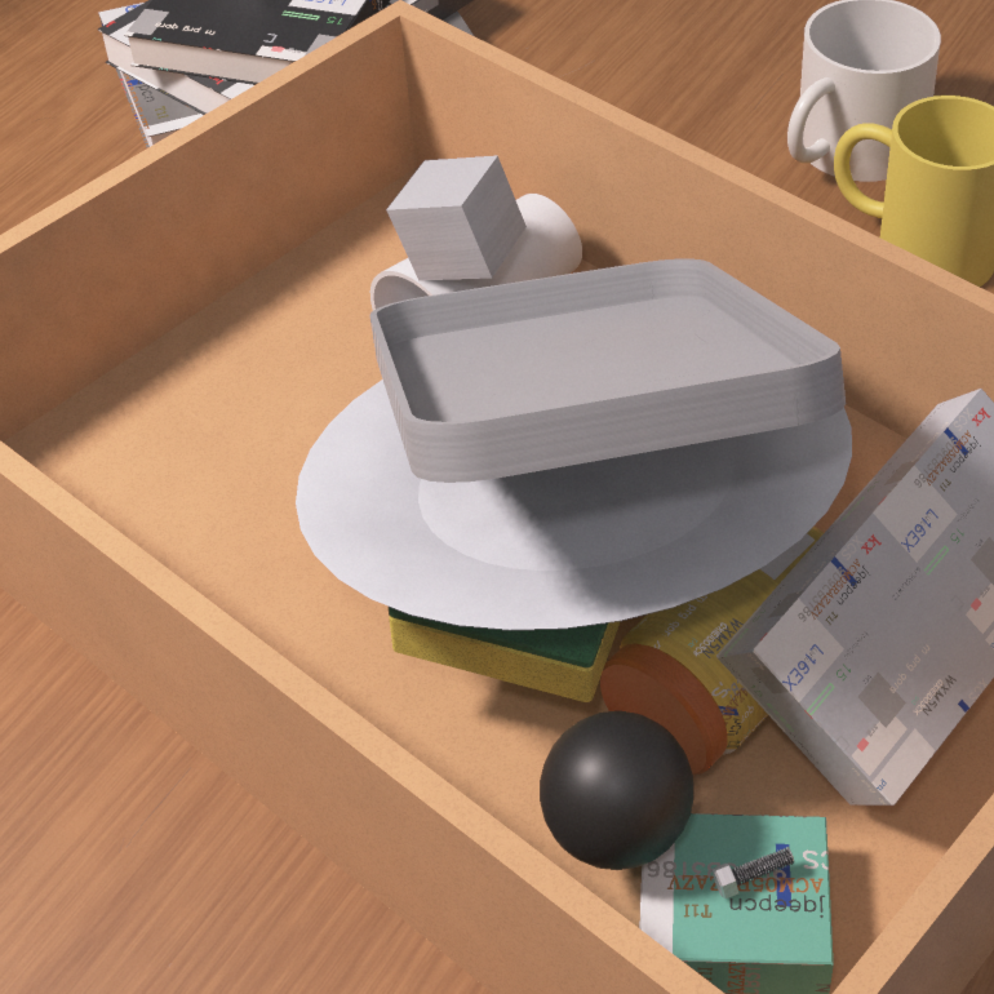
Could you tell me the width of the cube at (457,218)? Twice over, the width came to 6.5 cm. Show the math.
True size = 6.5 cm (your figure)
Answer: 6.5 cm
